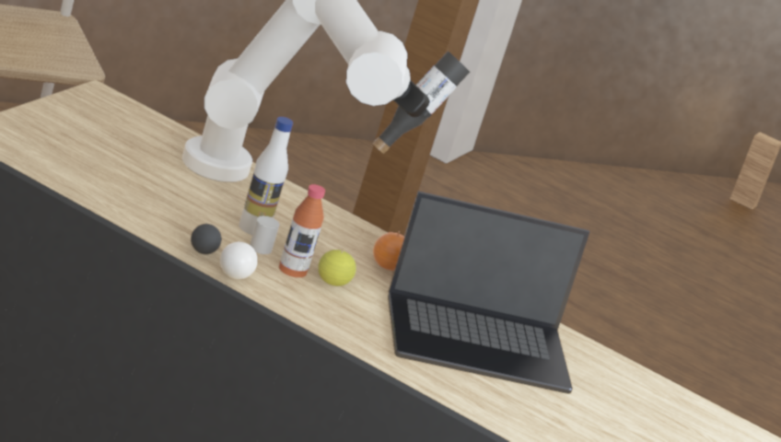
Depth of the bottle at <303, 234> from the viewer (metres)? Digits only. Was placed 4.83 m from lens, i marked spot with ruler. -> 4.83
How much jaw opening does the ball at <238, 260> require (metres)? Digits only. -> 0.08
